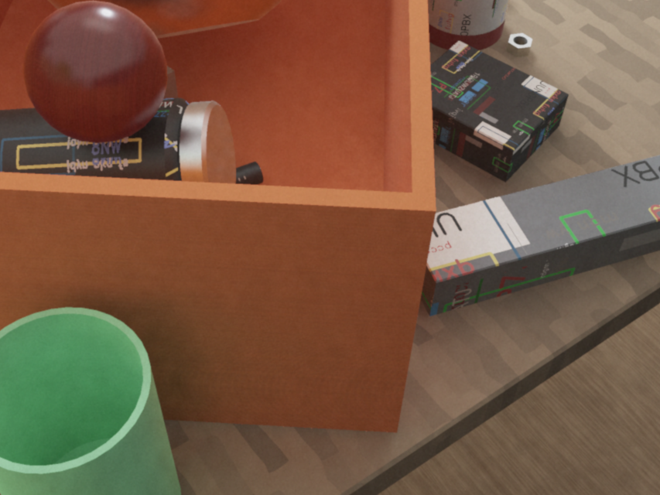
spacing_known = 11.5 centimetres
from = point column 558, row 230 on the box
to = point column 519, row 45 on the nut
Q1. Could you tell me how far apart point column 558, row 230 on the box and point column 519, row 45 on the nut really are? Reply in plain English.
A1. 11.5 centimetres

